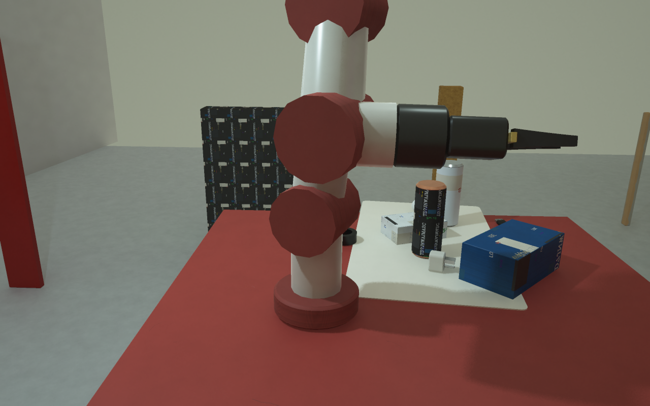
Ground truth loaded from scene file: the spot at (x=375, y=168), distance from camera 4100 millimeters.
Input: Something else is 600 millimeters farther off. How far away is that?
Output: It works out to 4700 millimeters.
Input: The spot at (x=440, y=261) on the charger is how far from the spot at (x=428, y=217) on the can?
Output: It comes to 71 millimeters.
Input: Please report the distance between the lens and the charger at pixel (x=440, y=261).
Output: Depth: 737 millimeters.
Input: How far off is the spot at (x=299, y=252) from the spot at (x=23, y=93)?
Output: Straight line: 3913 millimeters.
